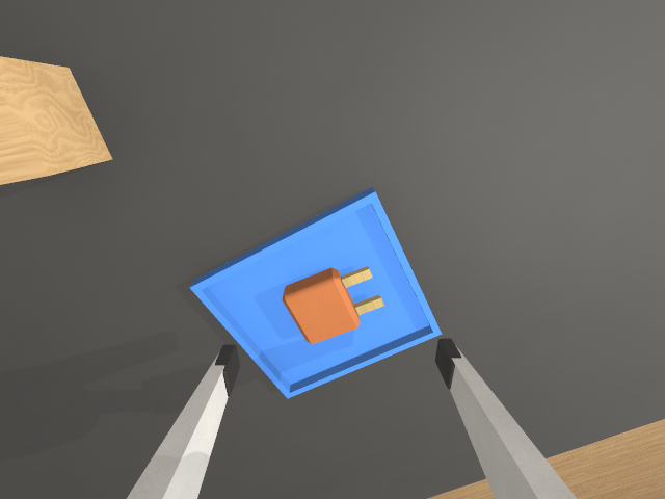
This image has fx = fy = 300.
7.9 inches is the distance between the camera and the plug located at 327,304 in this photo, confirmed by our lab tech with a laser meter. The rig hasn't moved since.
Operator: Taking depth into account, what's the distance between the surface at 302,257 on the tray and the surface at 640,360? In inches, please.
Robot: 12.6
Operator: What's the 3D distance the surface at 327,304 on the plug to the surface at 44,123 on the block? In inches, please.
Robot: 6.7
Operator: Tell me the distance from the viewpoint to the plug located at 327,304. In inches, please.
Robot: 7.9
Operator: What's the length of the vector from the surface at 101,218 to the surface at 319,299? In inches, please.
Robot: 5.8
